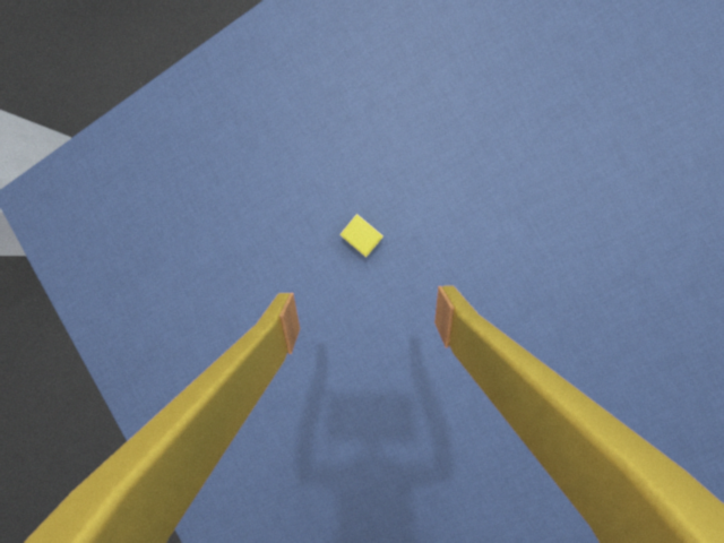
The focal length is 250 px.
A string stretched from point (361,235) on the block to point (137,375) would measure 26 cm.
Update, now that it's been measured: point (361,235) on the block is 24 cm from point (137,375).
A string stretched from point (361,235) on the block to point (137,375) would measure 24 cm.
